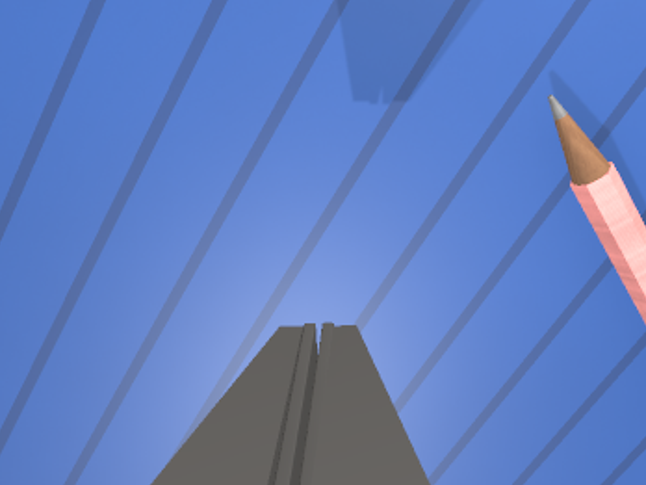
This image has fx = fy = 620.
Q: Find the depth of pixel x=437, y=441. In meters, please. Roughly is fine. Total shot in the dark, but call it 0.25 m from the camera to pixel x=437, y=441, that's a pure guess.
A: Approx. 0.17 m
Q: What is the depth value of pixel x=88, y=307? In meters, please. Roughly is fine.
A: Approx. 0.16 m
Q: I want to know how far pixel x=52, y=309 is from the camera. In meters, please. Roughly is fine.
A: Approx. 0.16 m
